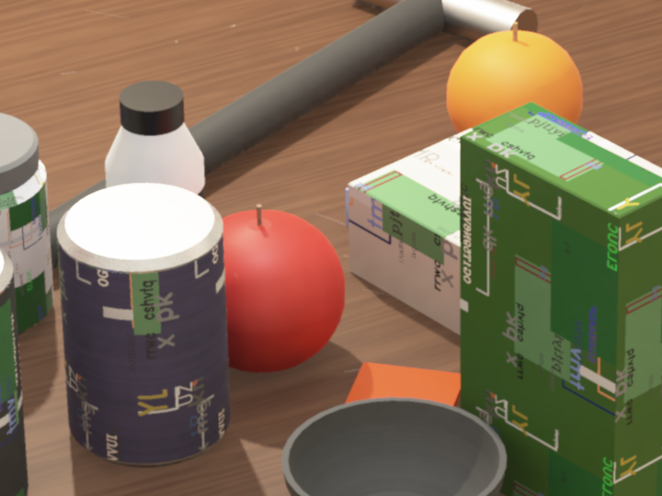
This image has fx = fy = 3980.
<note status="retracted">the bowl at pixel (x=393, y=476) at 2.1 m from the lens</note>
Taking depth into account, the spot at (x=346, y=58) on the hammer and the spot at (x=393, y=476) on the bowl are 0.37 m apart.
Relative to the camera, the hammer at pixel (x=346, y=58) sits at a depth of 2.07 m.
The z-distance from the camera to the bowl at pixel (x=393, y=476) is 1.77 m.
